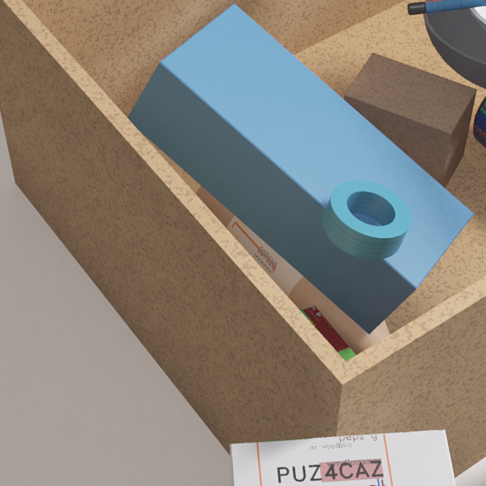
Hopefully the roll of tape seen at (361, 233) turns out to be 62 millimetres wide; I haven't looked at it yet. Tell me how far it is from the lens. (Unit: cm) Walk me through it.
Real span ≈ 5.1 cm
Opposite edges: (327, 204), (404, 235)
Apparent span = √((404 − 327)² + (235 − 204)²) = 83 px
Focal length ≈ 1270 px
Depth = focal length × real span ÷ apparent span = 1270 × 5.1 ÷ 83 = 78.0 cm
